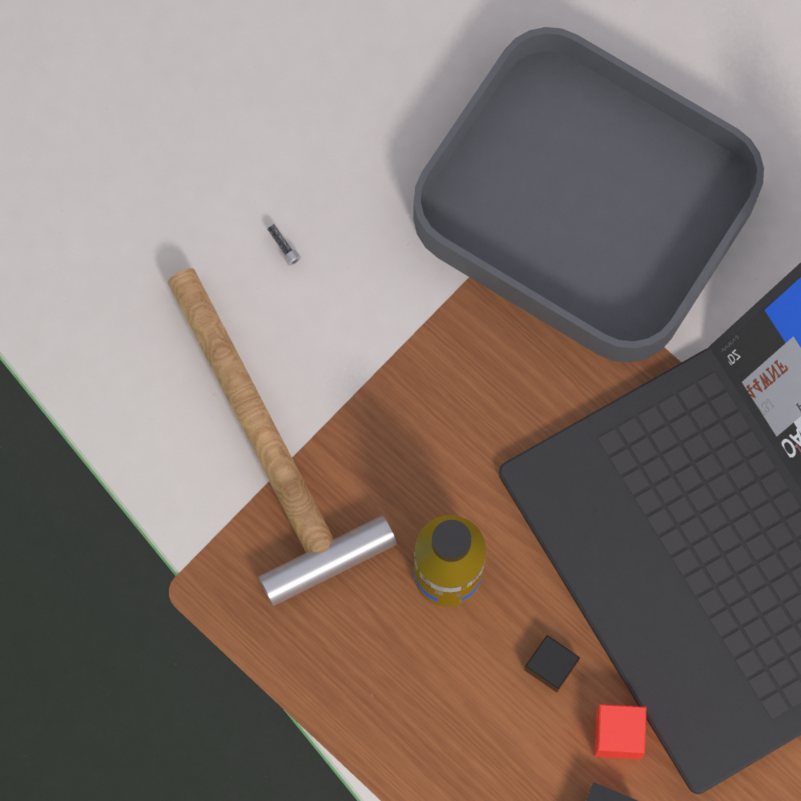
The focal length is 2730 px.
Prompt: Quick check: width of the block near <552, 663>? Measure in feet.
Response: 0.1 feet wide.

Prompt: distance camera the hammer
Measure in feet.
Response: About 7.2 feet from the camera.

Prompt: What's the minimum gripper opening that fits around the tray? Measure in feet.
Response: Looks like 0.8 feet.

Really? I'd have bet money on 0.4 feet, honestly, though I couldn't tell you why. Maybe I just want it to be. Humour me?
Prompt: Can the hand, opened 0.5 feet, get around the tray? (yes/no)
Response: no

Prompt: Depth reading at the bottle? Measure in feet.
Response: 6.8 feet.

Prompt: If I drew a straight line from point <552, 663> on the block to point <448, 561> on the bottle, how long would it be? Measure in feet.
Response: Close to 0.5 feet.

